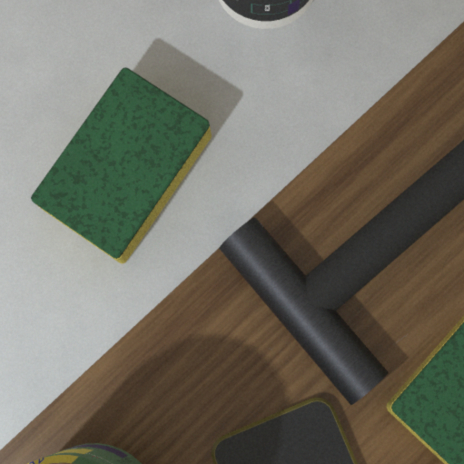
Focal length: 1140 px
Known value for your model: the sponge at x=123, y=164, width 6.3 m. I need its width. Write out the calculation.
6.3 m can't be right, so I'll go by the picture.
Distance ≈ 63.0 cm
Edge pixels: (76, 131), (170, 195)
Apparent size = sqrt((170 - 76)^2 + (195 - 131)^2) = 114 px
Real size = distance * apparent size / focal length = 63.0 * 114 / 1140 = 6.3 cm
